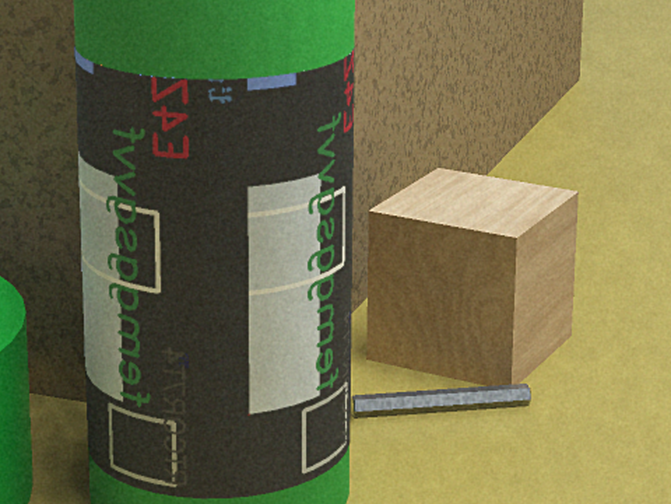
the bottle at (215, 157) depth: 43.9 cm
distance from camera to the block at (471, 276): 55.8 cm
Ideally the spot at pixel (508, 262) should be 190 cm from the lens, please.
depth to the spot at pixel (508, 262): 55.1 cm
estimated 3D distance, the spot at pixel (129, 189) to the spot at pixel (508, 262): 14.3 cm
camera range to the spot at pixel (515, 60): 77.5 cm
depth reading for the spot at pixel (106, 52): 44 cm
